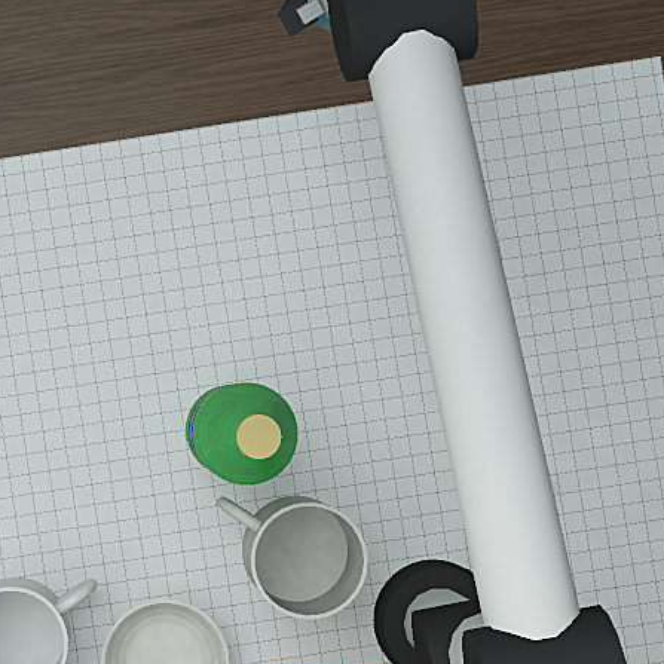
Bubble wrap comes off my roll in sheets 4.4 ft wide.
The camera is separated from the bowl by 5 ft.
